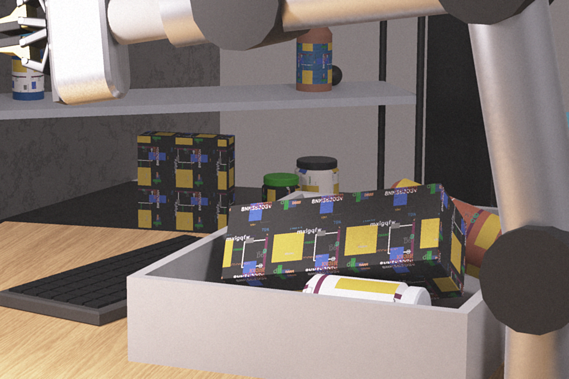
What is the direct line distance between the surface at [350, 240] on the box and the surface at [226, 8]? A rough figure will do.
Approximately 13 in

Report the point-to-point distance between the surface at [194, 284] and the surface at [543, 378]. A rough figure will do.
Approximately 14 in

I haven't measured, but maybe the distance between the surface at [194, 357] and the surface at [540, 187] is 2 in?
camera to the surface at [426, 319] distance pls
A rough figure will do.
Approximately 53 in

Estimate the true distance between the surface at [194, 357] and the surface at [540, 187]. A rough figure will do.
Approximately 16 in

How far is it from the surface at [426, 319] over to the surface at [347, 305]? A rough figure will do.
Approximately 3 in

